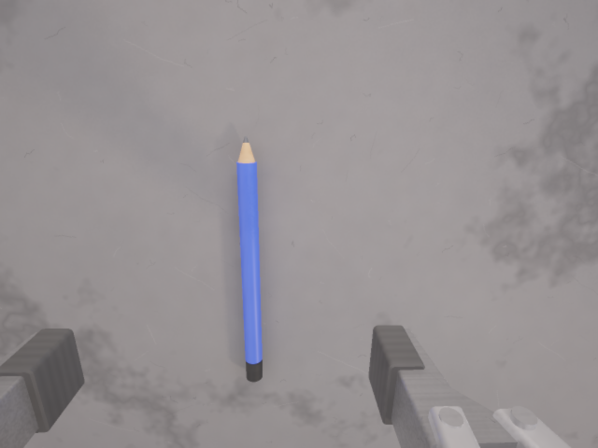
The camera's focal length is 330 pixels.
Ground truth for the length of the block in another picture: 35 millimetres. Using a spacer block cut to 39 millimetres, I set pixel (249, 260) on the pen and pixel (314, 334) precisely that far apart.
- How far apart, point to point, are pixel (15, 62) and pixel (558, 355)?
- 206 millimetres
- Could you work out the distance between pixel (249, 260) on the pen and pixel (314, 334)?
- 39 millimetres
